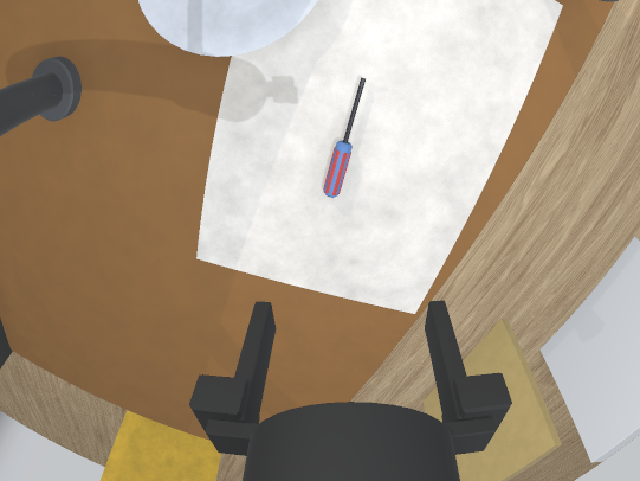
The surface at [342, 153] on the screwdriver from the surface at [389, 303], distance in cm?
26 cm
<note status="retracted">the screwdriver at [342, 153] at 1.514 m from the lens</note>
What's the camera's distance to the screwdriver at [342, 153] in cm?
41.8 cm
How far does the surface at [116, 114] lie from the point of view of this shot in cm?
42.2 cm
